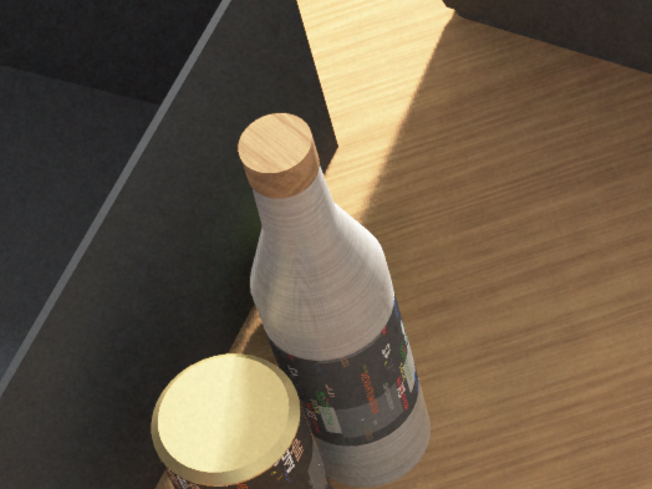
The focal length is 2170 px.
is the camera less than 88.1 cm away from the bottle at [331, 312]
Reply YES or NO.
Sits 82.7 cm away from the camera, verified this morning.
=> YES
